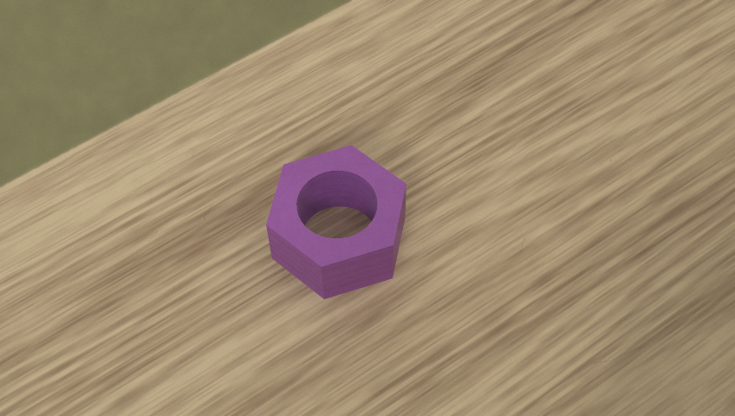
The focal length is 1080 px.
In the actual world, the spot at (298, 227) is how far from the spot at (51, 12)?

139.9cm

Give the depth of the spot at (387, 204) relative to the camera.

27.1cm

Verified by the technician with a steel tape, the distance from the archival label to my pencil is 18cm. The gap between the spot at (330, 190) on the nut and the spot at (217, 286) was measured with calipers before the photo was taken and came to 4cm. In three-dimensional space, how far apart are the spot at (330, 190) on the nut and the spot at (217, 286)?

4cm

